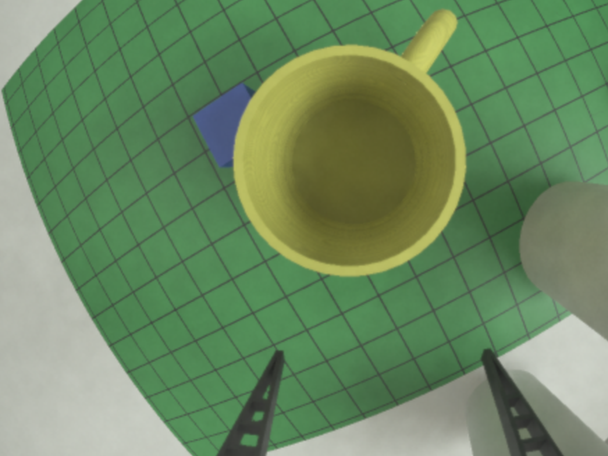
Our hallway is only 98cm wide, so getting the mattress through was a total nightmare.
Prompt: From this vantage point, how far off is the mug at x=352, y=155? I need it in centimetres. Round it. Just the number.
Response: 18

